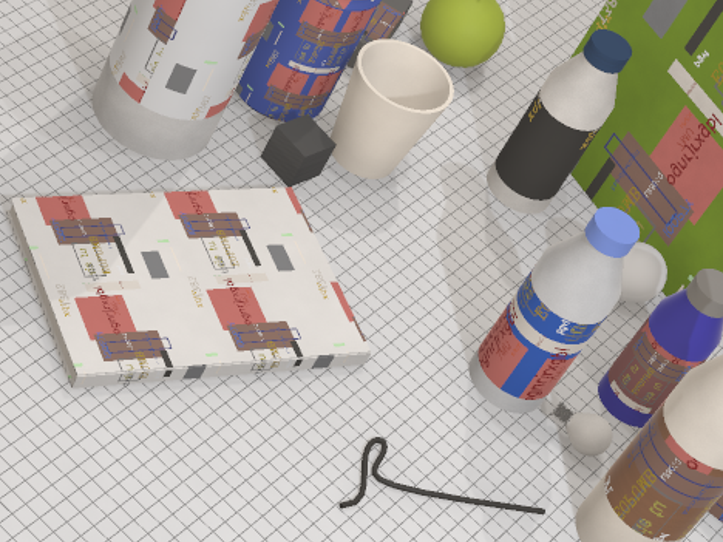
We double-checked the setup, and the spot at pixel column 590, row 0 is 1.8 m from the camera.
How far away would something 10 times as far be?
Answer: 18 m
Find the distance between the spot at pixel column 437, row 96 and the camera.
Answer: 1.52 m
